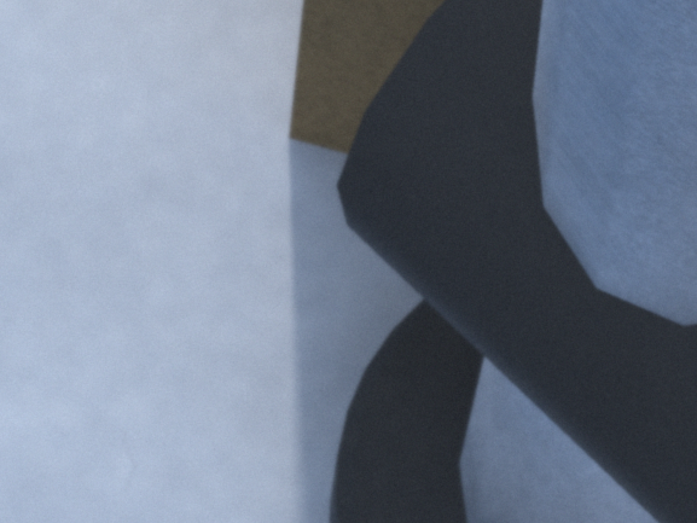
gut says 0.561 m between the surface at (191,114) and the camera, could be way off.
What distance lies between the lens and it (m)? 0.899
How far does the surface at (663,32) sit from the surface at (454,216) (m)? 0.124
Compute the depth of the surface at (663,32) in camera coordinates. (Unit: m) 0.557
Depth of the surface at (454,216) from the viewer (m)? 0.674
